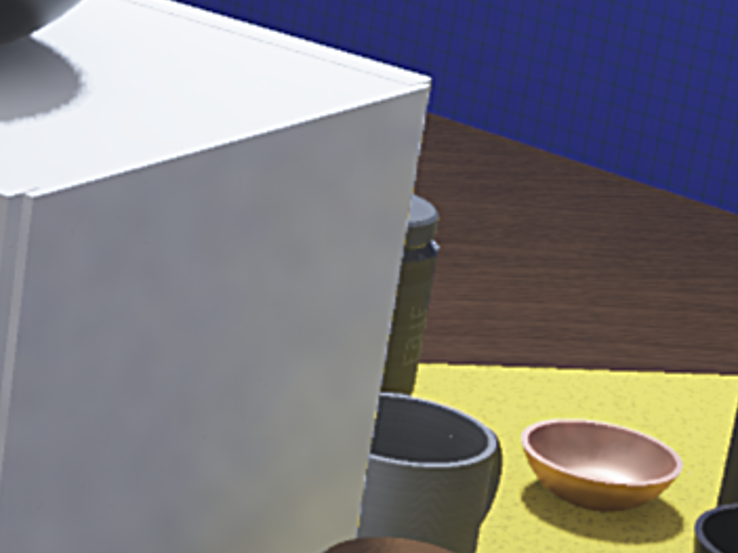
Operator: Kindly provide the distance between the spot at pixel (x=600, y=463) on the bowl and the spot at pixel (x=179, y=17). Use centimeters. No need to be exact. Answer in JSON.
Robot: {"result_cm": 43}
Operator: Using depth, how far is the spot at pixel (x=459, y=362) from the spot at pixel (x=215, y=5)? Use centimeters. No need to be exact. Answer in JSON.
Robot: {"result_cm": 172}
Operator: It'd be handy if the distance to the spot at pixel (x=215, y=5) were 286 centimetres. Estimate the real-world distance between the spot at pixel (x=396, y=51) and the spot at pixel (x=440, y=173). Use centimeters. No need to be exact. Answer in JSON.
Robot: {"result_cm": 47}
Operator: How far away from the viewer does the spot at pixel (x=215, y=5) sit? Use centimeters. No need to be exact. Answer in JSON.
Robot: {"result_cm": 548}
